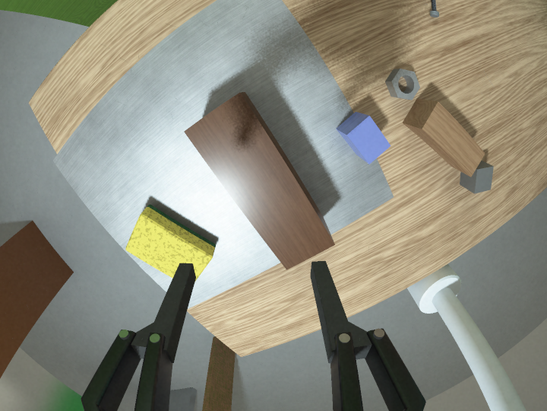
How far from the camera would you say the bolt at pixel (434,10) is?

Around 200 millimetres

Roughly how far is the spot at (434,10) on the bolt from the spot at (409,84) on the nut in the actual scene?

Around 104 millimetres

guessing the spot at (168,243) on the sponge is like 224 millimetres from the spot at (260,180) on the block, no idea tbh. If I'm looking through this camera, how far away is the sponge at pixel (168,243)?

Around 291 millimetres

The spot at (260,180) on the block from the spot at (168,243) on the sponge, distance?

Around 147 millimetres

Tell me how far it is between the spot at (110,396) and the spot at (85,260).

Around 1791 millimetres

